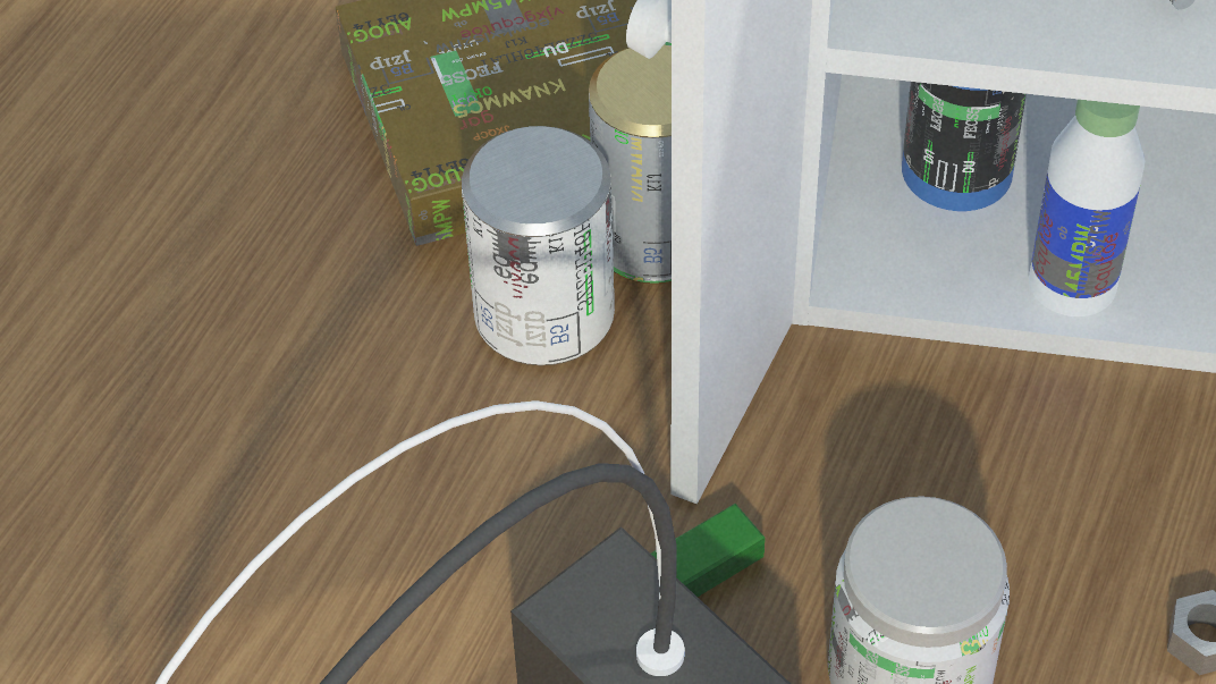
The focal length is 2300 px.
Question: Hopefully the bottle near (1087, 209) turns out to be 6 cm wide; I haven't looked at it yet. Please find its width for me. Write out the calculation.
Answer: Depth ≈ 115.1 cm
Endpoints: (1043, 199), (1132, 216)
Size in pixels = sqrt((1132 - 1043)^2 + (216 - 199)^2) = 91 px
Physical size = depth * size in pixels / focal length = 115.1 * 91 / 2300 = 4.6 cm
